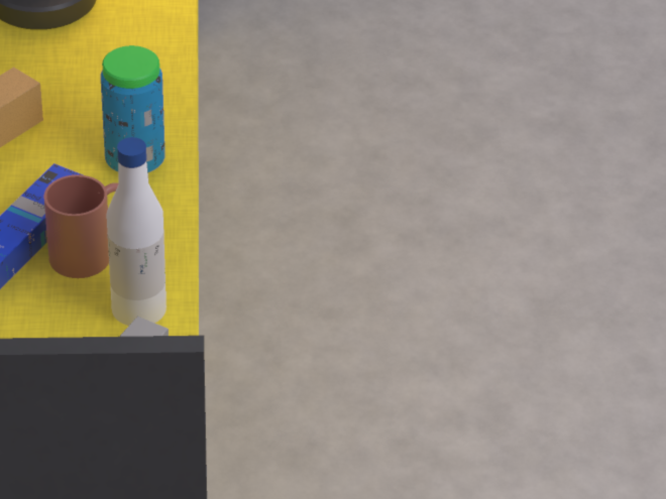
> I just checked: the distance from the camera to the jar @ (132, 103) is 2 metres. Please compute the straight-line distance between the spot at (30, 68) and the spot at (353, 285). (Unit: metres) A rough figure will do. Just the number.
0.8
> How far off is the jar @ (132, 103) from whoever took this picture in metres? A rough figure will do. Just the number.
2
